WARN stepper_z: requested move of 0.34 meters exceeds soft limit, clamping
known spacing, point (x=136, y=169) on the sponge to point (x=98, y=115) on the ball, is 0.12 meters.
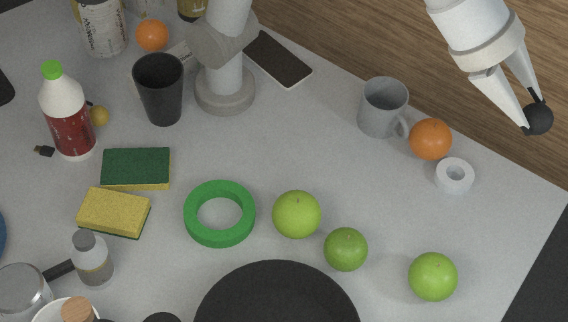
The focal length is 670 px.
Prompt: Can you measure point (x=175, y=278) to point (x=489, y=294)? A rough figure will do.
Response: 0.44 meters

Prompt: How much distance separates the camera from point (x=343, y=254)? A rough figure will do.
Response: 0.91 meters

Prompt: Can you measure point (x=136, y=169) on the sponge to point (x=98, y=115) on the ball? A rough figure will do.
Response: 0.12 meters

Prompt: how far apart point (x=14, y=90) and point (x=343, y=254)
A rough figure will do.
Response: 0.62 meters

